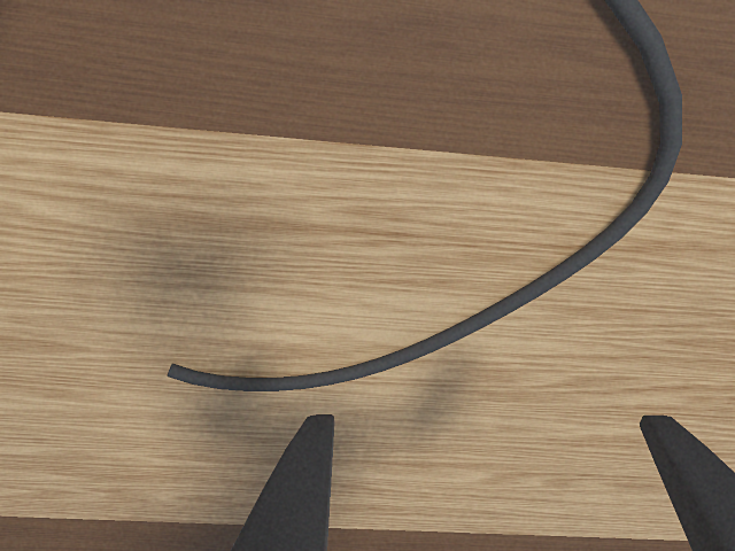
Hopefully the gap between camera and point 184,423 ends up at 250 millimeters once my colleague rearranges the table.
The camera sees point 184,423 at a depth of 270 millimeters.
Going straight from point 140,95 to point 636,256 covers 182 millimeters.
